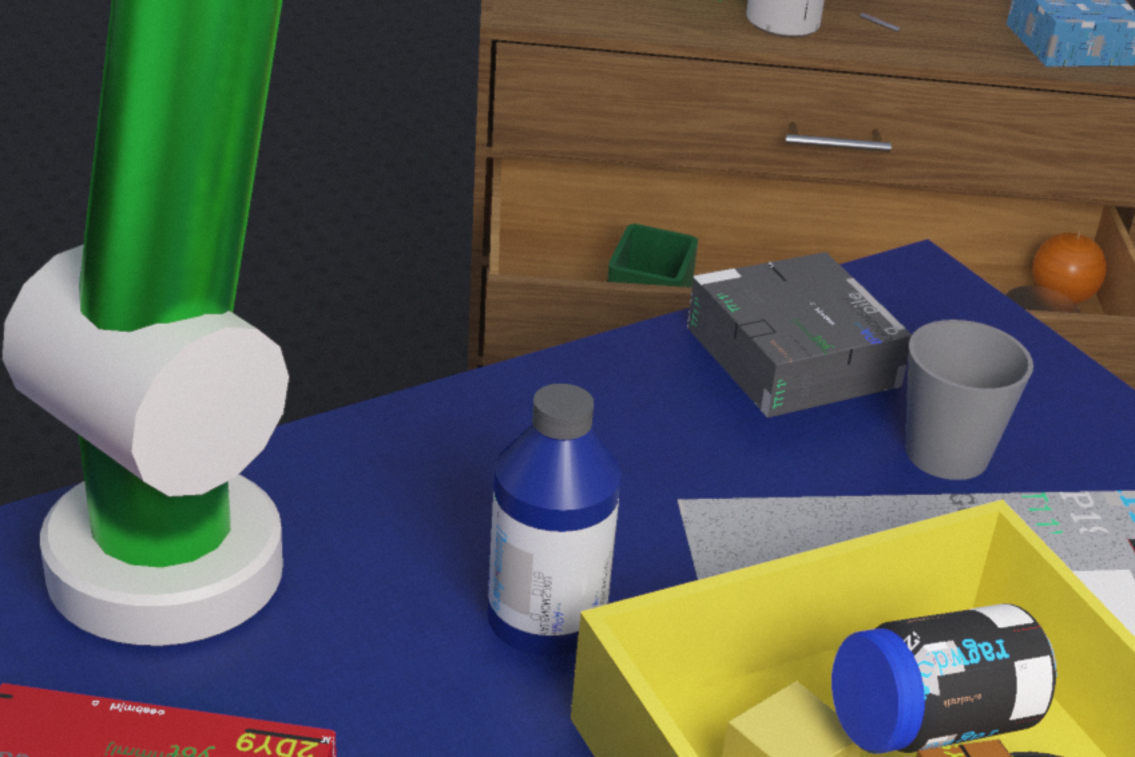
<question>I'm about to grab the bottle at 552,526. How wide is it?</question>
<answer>about 63 millimetres</answer>
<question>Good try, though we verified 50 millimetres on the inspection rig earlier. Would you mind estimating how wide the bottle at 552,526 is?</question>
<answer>50 millimetres</answer>
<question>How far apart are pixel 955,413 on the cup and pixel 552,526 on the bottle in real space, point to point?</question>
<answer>about 240 millimetres</answer>
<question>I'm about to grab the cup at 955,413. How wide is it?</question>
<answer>about 55 millimetres</answer>
